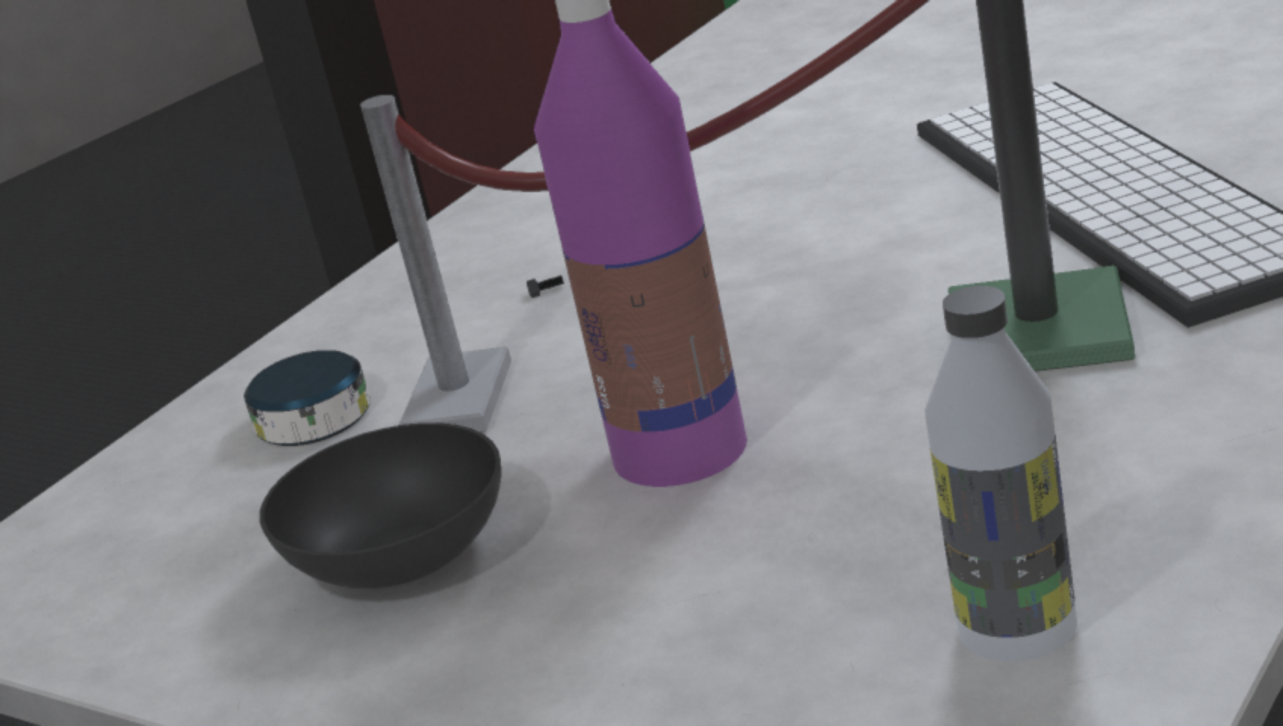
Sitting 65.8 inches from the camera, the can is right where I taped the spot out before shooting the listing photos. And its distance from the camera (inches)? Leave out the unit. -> 65.8
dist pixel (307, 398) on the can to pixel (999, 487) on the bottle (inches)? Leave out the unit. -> 27.5
